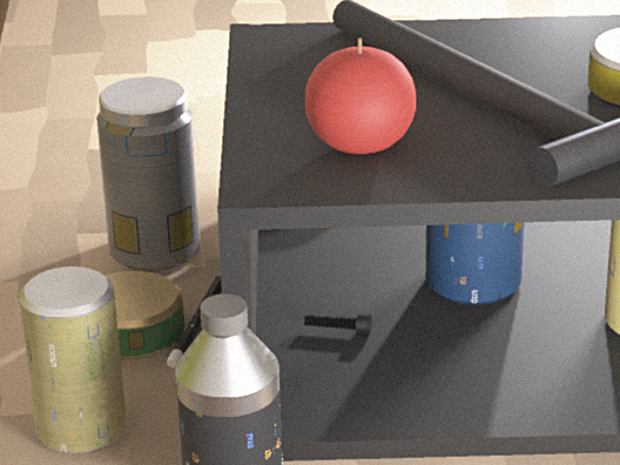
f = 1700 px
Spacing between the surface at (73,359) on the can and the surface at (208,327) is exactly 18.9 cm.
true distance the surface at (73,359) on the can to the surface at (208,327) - 18.9 cm
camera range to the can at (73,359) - 164.1 cm
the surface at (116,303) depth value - 186.1 cm
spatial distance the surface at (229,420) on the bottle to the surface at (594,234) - 66.8 cm
